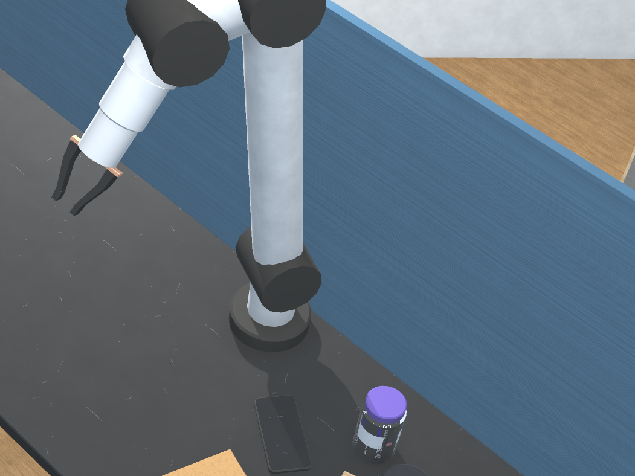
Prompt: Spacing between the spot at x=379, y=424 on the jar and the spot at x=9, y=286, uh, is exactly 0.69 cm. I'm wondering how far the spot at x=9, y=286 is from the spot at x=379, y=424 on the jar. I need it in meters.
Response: It looks closer to 0.69 meters, so I'd double-check that 0.69 cm.

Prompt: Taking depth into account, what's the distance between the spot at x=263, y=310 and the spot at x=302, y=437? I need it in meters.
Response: The distance is about 0.23 meters.

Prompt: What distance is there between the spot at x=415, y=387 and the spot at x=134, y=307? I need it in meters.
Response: roughly 0.59 meters

